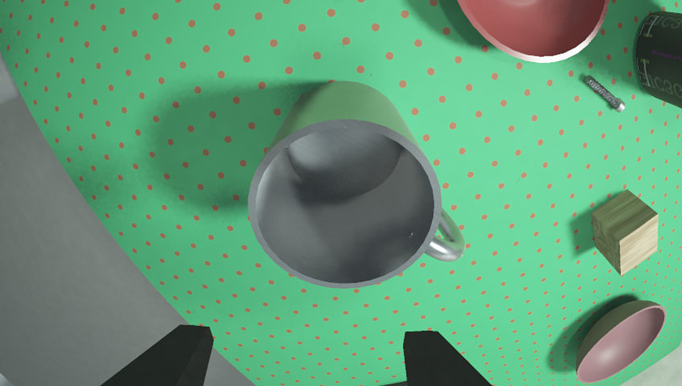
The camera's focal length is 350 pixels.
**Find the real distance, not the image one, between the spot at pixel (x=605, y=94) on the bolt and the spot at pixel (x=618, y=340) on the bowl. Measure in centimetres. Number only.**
30.8

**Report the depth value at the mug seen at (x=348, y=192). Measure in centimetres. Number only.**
21.7

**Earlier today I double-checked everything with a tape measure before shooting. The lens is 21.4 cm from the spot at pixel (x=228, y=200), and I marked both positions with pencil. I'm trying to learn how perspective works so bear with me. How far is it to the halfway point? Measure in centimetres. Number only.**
10.7

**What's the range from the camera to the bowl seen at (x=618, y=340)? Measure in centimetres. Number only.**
28.7

